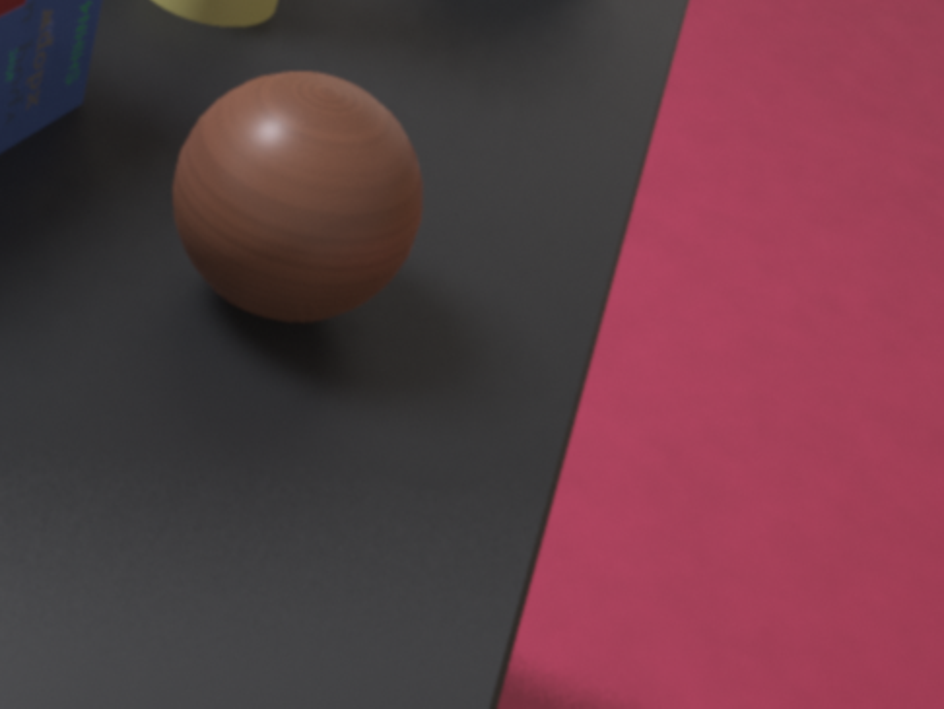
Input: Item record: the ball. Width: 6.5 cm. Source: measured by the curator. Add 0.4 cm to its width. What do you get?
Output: 6.9 cm.
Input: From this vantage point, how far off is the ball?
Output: About 43.4 cm.
